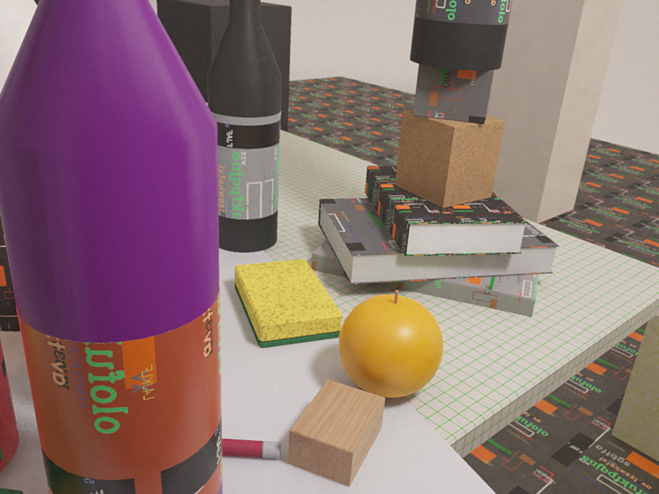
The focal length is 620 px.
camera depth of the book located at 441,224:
0.582 metres.
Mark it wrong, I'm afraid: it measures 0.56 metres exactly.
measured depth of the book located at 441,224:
0.56 metres.
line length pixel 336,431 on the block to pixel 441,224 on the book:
0.246 metres.
